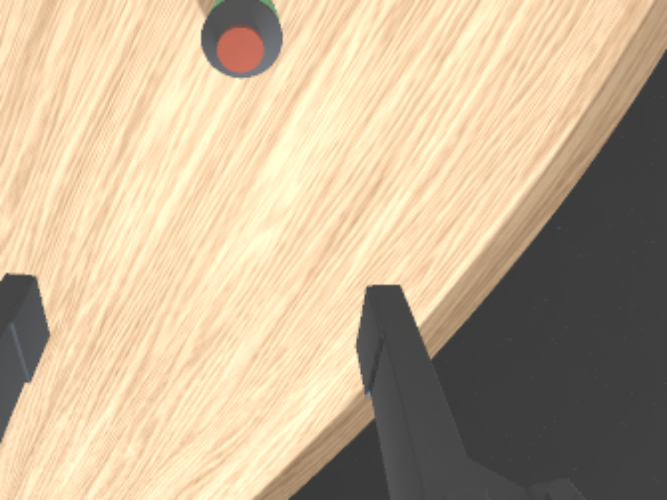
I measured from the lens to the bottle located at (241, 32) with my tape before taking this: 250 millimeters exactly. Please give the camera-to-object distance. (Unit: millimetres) That's 250 millimeters.
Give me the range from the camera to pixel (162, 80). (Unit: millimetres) The depth is 348 millimeters.
